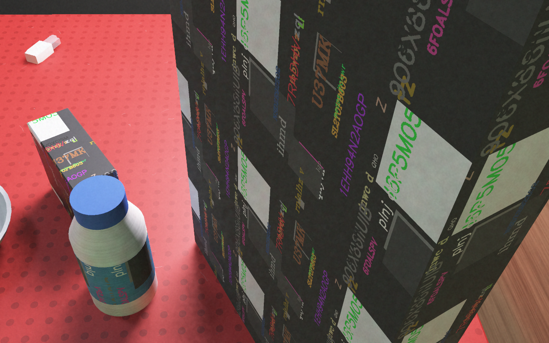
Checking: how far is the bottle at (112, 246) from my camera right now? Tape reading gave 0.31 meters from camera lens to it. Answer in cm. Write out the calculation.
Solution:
Depth ≈ 31.0 cm (from the question)
Answer: 31.0 cm
